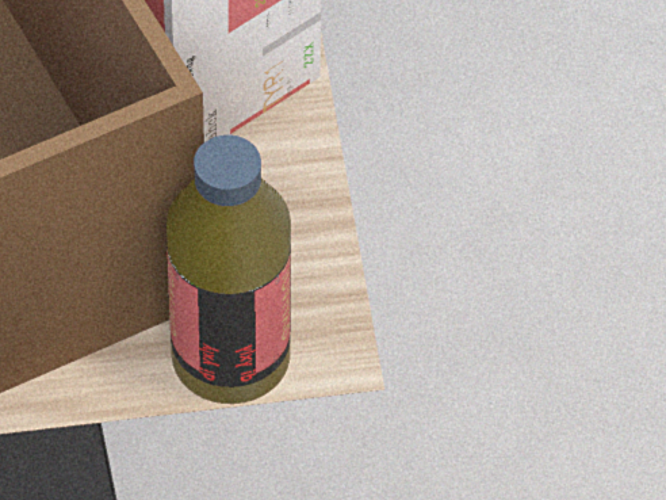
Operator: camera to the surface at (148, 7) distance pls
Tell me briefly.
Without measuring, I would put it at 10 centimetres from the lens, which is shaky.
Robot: It's 197 centimetres away.
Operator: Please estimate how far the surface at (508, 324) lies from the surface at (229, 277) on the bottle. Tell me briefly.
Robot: It's about 115 centimetres.
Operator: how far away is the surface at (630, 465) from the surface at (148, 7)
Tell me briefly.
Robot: About 113 centimetres, straight-line.
